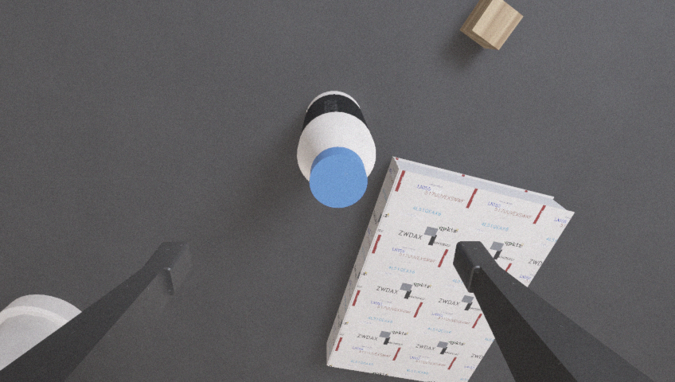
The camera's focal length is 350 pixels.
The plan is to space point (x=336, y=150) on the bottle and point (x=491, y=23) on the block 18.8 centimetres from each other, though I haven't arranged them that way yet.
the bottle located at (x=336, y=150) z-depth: 17.9 centimetres
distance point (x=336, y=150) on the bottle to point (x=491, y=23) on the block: 16.1 centimetres
